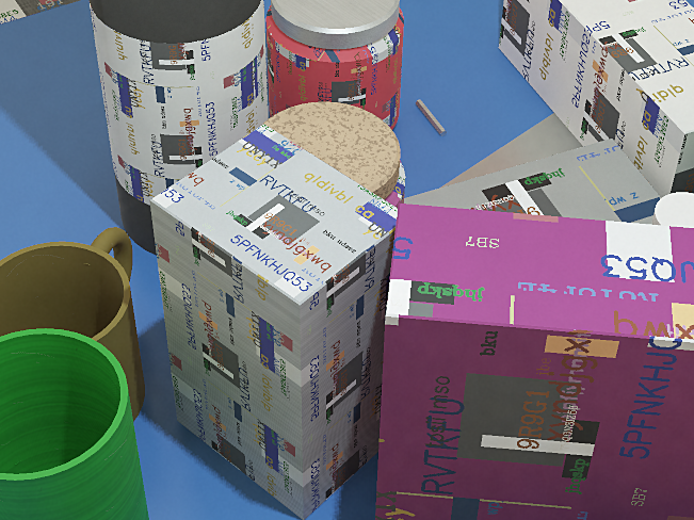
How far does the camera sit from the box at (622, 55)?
The depth is 79.1cm.
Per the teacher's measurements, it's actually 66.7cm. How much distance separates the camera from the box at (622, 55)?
It's 66.7cm away.
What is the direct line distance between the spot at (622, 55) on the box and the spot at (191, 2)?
It comes to 22.8cm.
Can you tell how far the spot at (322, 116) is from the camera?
59.3cm.
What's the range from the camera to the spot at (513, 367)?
It's 45.7cm away.
